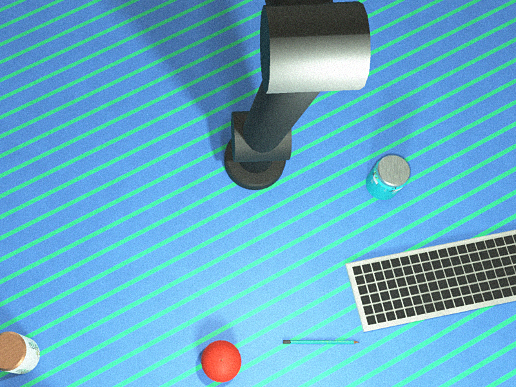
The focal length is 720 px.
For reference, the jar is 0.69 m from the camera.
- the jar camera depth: 0.69 m
